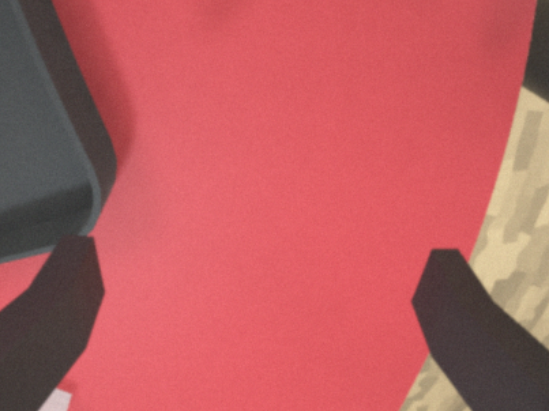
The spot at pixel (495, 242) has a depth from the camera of 118.2 centimeters.
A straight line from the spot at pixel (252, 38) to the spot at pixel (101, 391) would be 28.4 centimeters long.
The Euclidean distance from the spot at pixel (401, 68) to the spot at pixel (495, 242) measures 119.8 centimeters.
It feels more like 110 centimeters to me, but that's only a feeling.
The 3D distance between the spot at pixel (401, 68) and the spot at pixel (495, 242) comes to 119.8 centimeters.
